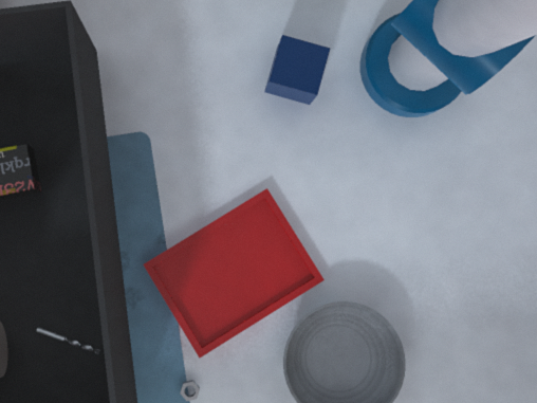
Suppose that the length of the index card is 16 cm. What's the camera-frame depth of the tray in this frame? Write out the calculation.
Real size ≈ 16.1 cm
Edges: (171, 311), (295, 234)
Size in pixels = √((295 - 171)² + (311 - 234)²) = 146 px
Focal length ≈ 700 px
Depth = focal length · real size / size in pixels = 700 · 16.1 / 146 = 77.2 cm
